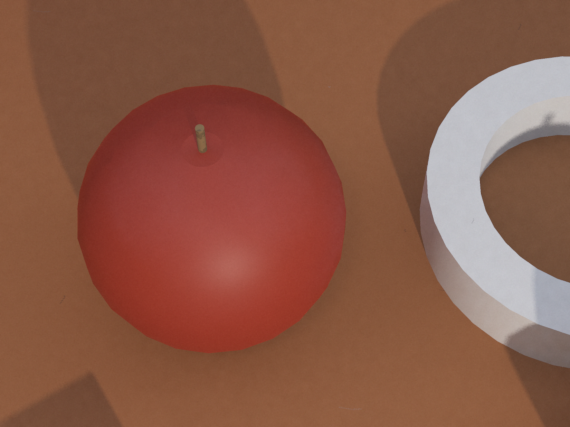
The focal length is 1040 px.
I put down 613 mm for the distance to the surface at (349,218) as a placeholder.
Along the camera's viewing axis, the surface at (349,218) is 367 mm out.
